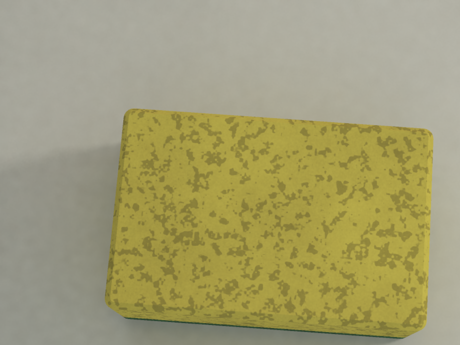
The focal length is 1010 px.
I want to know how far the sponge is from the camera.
12.9 inches
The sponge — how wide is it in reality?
2.8 inches
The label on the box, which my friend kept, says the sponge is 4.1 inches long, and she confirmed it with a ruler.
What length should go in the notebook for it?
4.1 inches
